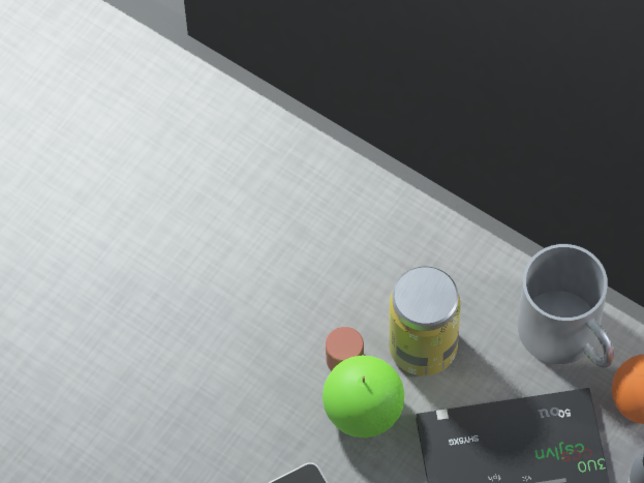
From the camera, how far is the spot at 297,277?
268 cm

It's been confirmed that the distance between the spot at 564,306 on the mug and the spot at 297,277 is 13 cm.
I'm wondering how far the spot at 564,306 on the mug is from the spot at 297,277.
13 cm

